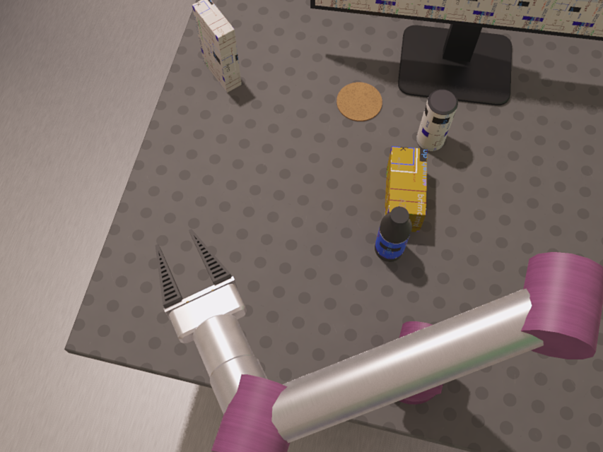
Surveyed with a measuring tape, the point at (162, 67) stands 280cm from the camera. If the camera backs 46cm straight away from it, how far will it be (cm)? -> That comes to 326cm.
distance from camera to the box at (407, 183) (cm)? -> Depth: 143.2cm.
